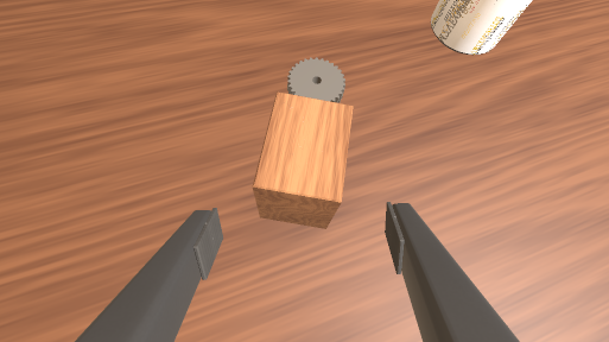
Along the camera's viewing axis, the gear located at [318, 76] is 0.249 metres out.
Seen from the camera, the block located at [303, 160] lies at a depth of 0.164 metres.
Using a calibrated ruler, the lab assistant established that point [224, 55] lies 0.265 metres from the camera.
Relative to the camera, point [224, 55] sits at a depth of 0.265 metres.
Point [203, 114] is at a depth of 0.242 metres.
